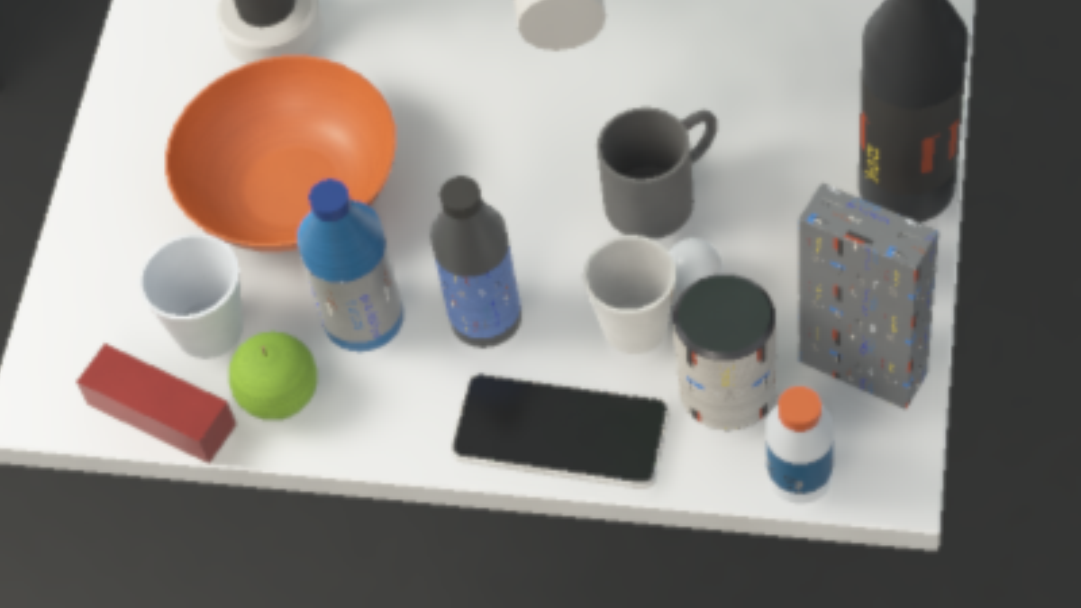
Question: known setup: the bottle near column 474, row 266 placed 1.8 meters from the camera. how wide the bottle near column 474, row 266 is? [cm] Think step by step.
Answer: Depth ~ 180.0 cm (given)
Edges: (439, 269), (508, 254)
Size in pixels = sqrt((508 - 439)**2 + (269 - 254)**2) = 71 px
Focal length ~ 2410 px
Physical size = depth * size in pixels / focal length = 180.0 * 71 / 2410 = 5.3 cm
